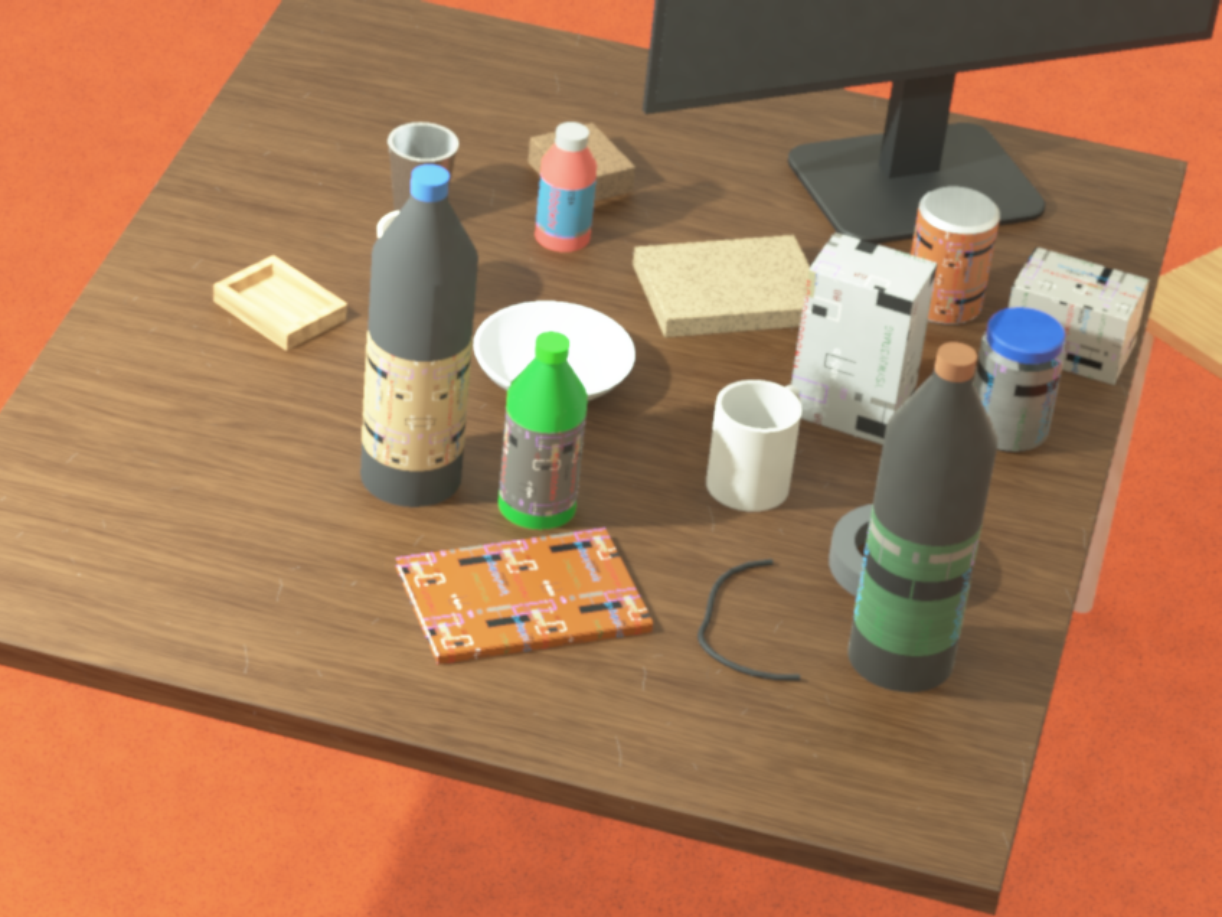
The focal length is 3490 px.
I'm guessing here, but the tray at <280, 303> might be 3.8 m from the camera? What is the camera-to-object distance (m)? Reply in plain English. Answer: 3.21 m, roughly.
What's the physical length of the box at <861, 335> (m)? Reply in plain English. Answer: Estimated 0.17 m.
